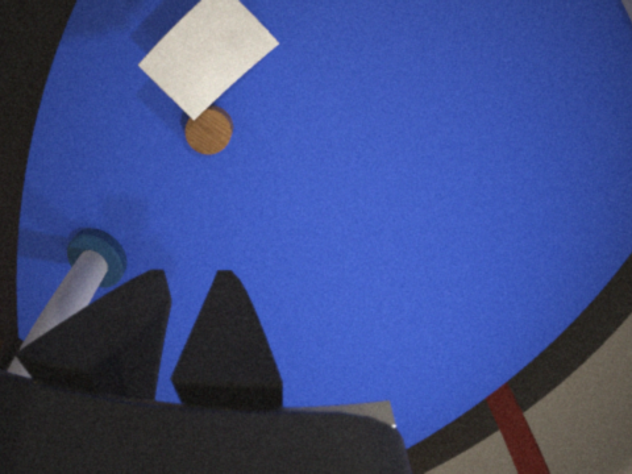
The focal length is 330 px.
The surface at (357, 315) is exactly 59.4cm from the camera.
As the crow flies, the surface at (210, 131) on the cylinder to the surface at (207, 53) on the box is 11.9cm.
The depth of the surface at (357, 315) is 59.4cm.
